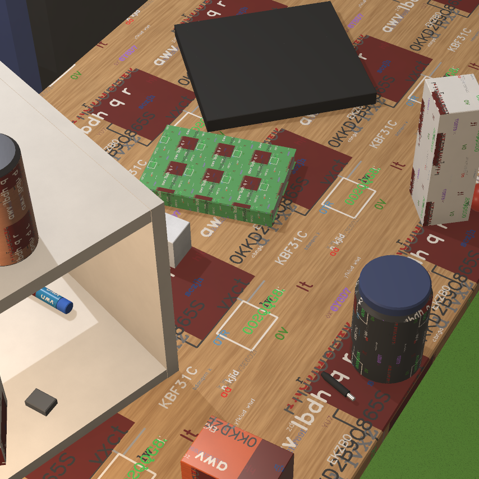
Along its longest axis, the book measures 0.2 metres.
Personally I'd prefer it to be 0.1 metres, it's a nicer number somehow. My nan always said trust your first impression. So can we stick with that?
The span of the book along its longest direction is 0.2 metres.
